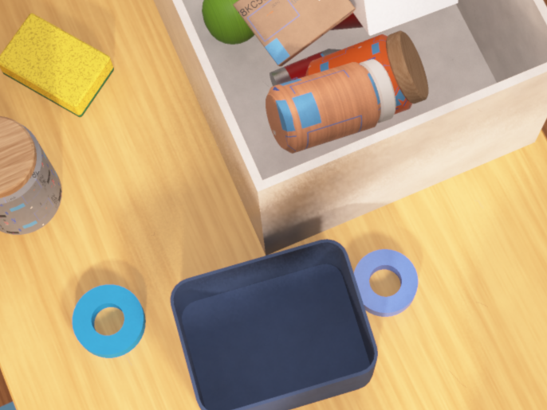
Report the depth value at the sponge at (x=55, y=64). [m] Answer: 1.362 m
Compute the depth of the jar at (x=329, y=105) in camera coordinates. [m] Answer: 1.18 m
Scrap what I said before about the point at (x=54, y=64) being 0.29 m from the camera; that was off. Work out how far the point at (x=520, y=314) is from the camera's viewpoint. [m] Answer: 1.311 m
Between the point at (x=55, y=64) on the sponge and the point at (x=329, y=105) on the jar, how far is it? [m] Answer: 0.332 m
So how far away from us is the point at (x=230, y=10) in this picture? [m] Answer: 1.339 m
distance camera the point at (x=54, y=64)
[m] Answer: 1.362 m
